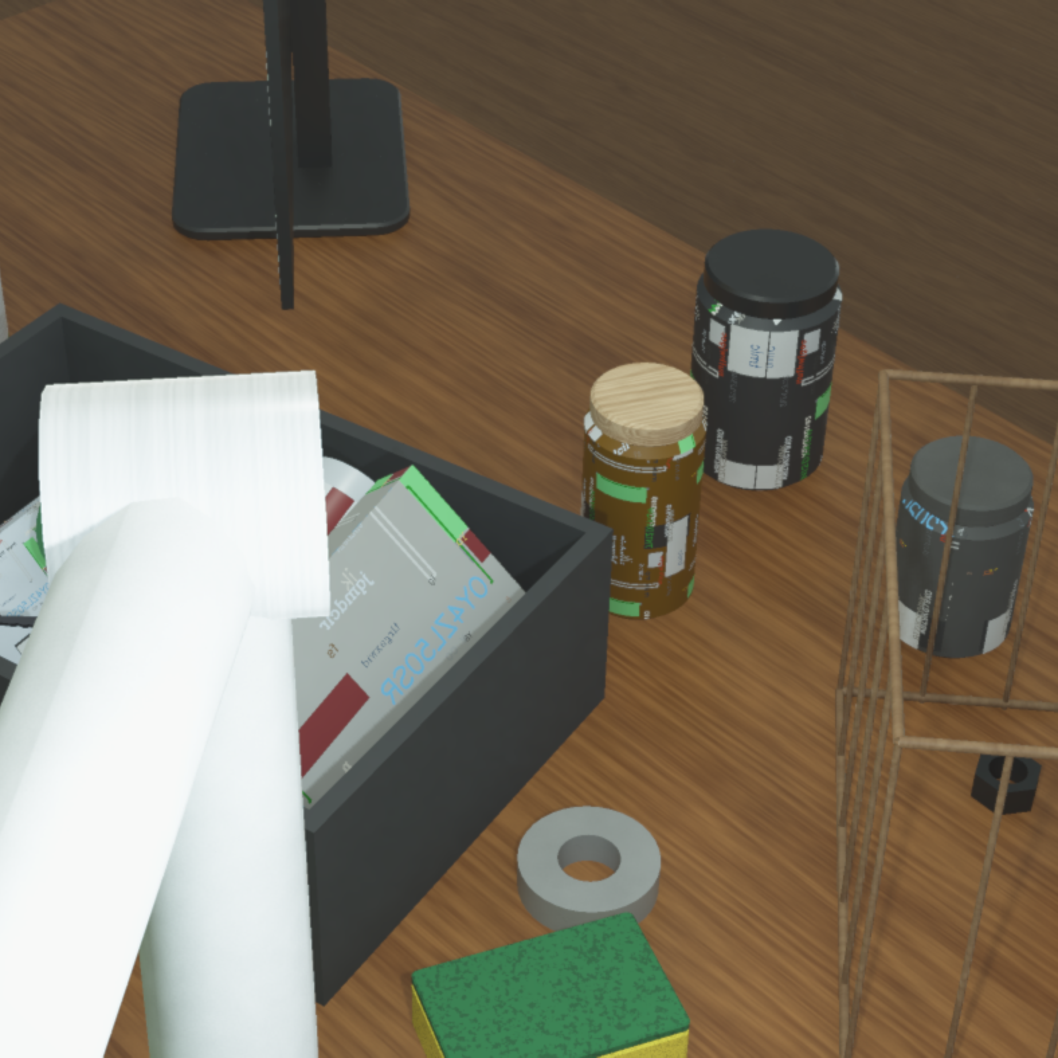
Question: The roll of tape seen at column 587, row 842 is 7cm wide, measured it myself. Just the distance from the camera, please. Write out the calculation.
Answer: Physical size ≈ 7.0 cm (as stated)
Edges: (517, 869), (659, 869)
Apparent size = 659 - 517 = 142 px
Focal length ≈ 2330 px
Depth = focal length · physical size / apparent size = 2330 · 7.0 / 142 = 114.9 cm
